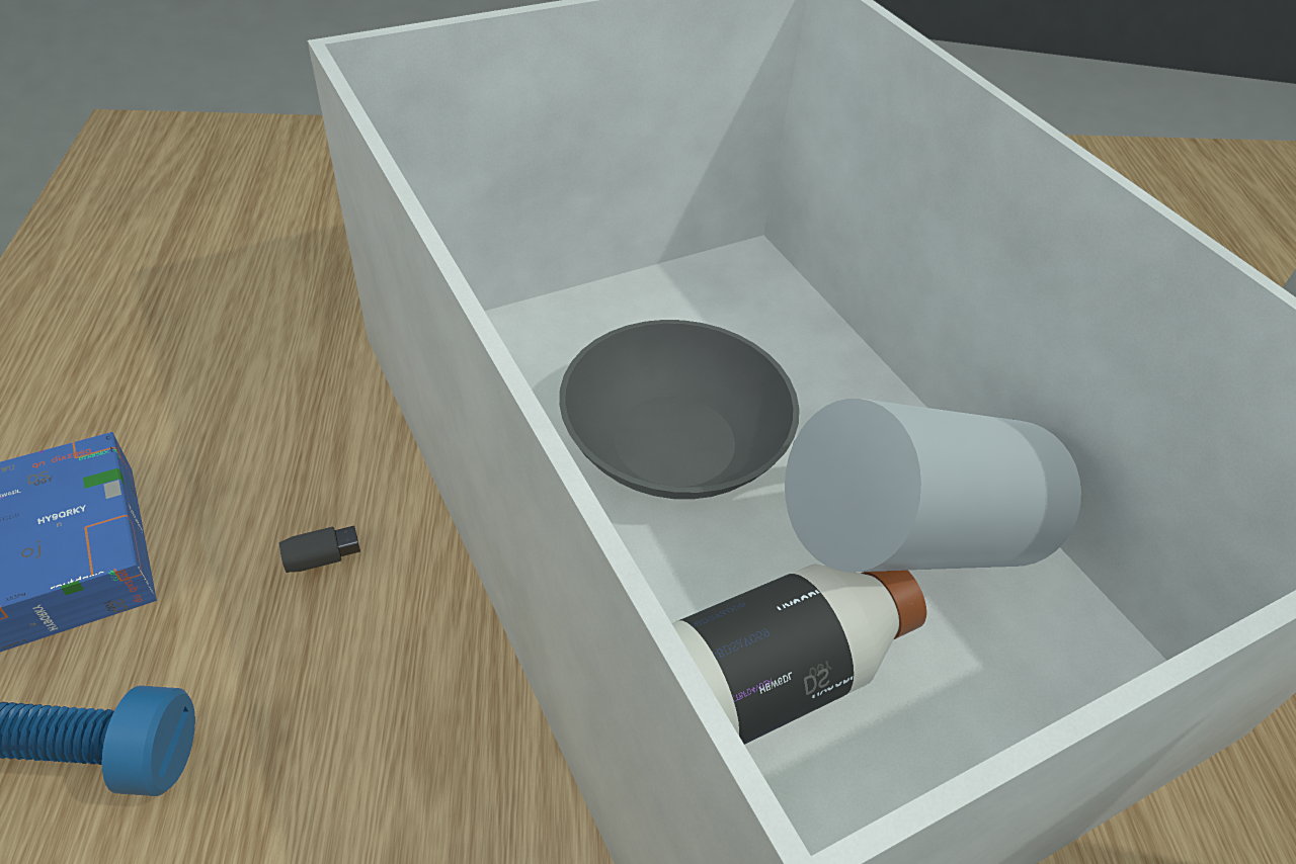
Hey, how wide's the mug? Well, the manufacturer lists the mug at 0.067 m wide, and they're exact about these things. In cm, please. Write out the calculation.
True span = 6.7 cm, as given
No estimate is needed, so the answer is 6.7 cm.
